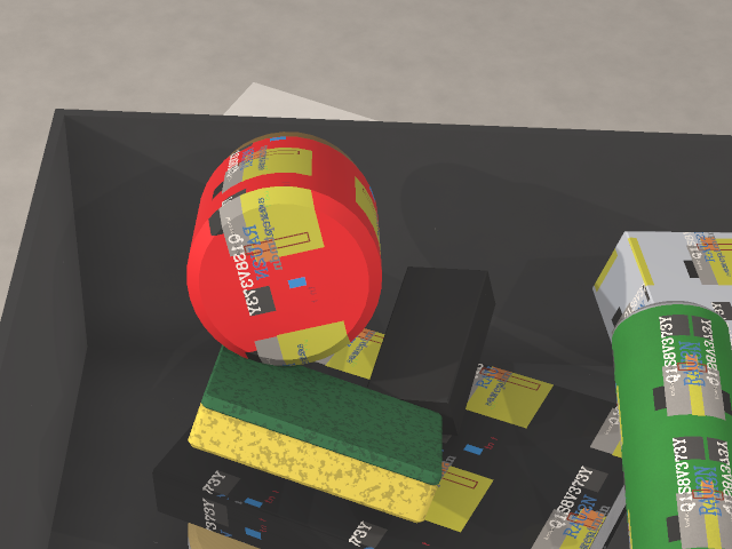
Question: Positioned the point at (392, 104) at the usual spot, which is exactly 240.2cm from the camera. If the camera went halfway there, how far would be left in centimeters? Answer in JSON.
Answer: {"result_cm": 120.1}

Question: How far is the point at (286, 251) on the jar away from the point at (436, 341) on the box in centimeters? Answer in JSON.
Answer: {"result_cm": 10.3}

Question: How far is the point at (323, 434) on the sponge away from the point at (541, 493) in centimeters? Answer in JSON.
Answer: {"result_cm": 11.6}

